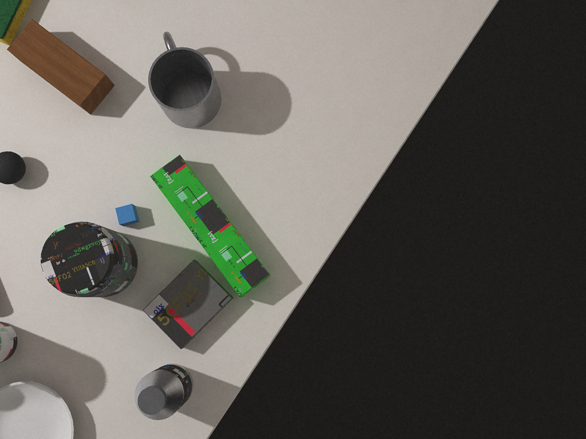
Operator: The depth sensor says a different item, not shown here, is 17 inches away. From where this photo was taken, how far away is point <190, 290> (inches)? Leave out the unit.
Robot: 34.8
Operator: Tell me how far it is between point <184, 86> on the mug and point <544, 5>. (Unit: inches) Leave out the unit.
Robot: 50.4
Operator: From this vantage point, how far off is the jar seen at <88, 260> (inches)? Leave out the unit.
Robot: 31
